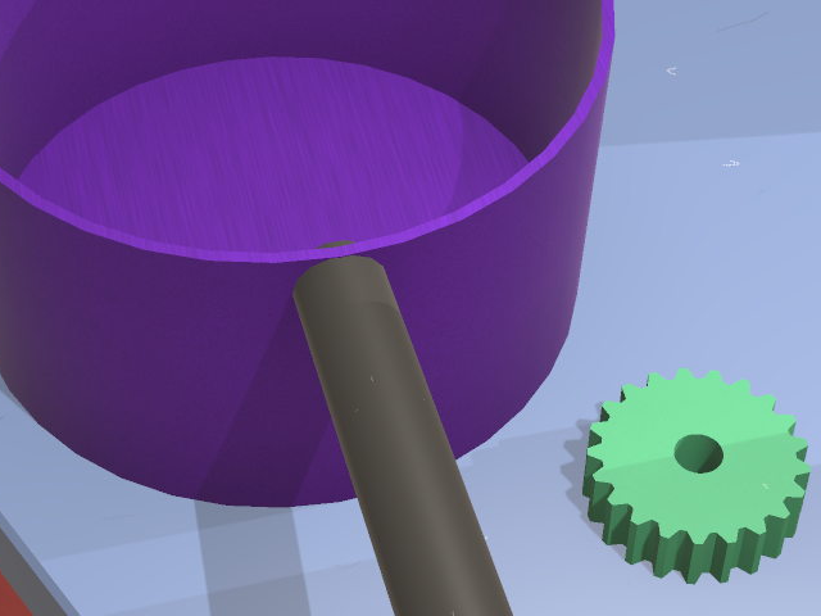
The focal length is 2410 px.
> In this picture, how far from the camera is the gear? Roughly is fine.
59cm
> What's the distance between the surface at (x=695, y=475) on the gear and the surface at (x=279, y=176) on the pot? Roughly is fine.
16cm
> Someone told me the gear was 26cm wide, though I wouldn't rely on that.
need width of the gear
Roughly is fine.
5cm
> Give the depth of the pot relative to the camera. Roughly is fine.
68cm
